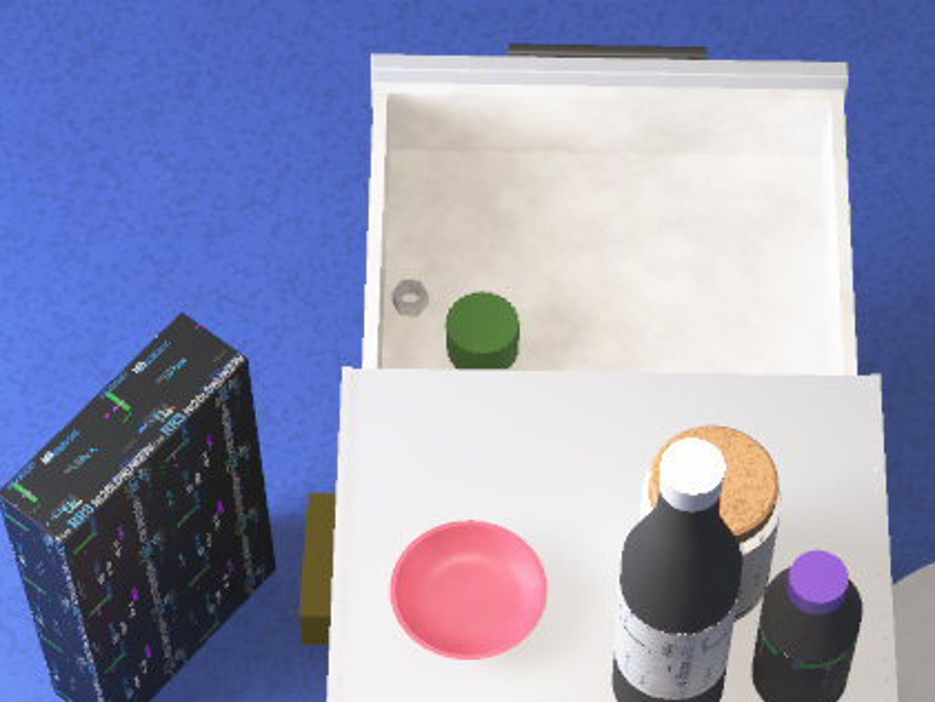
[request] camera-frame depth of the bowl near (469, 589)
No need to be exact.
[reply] 5 feet
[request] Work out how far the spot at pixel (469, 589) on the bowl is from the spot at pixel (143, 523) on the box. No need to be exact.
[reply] 1 foot
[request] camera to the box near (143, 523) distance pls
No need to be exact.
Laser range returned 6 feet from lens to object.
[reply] 6 feet
